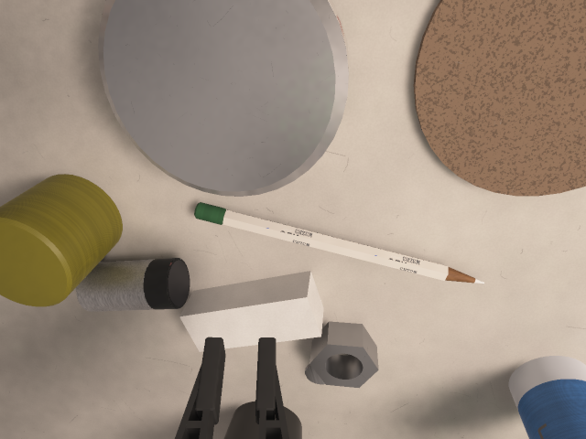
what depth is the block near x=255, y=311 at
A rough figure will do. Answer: approx. 20 cm
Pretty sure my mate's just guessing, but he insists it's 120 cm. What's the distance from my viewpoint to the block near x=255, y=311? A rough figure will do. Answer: approx. 20 cm
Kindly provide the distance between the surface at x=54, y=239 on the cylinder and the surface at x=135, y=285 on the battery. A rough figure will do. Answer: approx. 5 cm
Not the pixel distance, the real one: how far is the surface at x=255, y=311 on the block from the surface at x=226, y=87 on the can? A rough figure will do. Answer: approx. 11 cm
